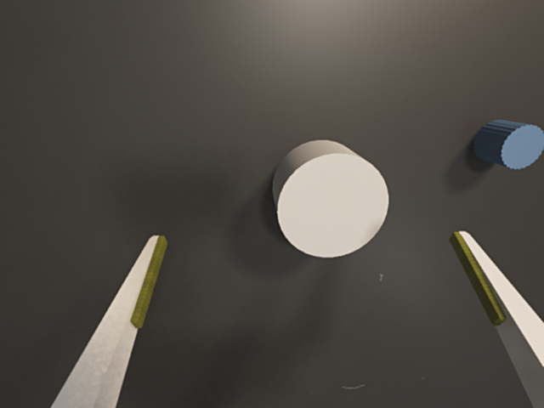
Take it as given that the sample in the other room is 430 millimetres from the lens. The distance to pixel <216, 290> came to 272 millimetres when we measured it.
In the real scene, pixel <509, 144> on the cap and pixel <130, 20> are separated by 262 millimetres, point to point.
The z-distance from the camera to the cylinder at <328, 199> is 198 millimetres.
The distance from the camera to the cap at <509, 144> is 210 millimetres.
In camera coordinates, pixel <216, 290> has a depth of 272 millimetres.
